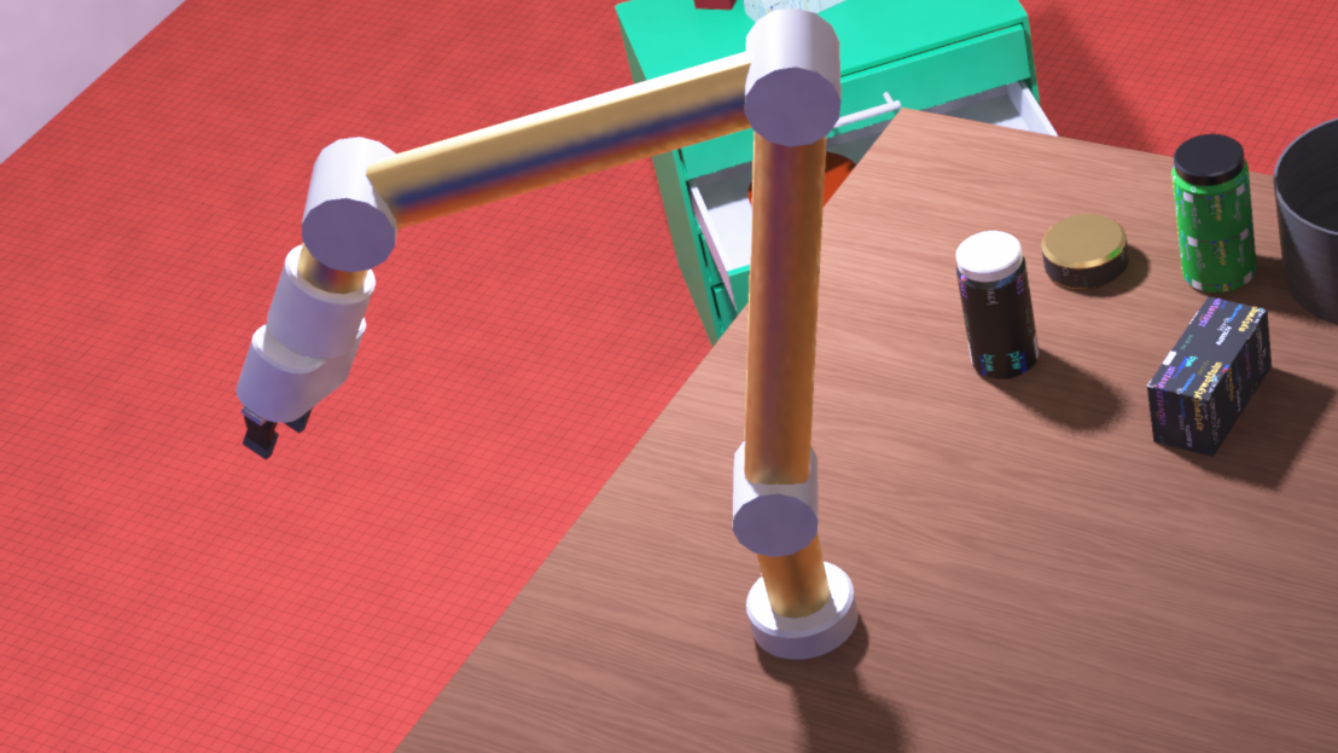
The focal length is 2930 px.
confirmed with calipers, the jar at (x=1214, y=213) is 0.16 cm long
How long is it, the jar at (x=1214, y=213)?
Roughly 0.16 m. The 0.16 cm figure must have the wrong number or unit.

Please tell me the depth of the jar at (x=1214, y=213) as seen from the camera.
2.8 m

